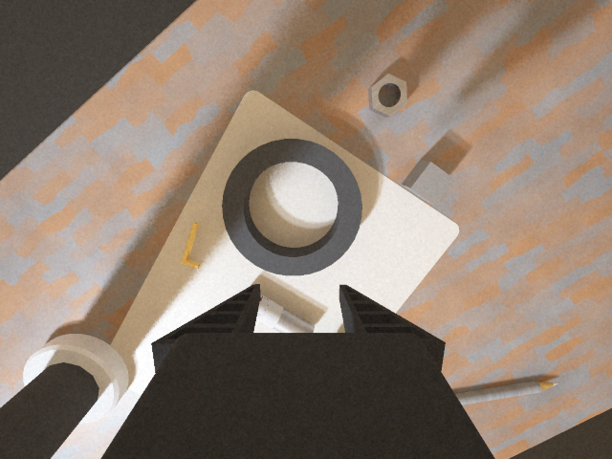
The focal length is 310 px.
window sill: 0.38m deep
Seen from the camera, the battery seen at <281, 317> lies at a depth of 0.28m.
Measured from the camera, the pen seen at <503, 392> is 0.31m away.
